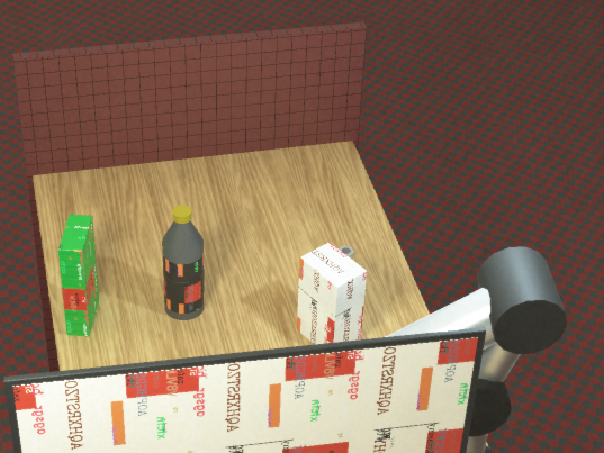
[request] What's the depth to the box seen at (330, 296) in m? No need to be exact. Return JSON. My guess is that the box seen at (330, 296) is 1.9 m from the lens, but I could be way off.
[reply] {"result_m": 2.1}
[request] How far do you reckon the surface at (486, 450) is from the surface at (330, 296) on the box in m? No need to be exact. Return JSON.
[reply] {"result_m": 0.3}
